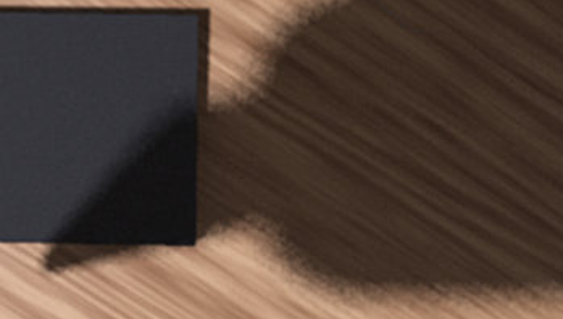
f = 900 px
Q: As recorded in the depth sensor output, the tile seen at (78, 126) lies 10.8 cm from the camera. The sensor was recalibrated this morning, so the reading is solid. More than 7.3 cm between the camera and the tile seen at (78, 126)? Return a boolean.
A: true
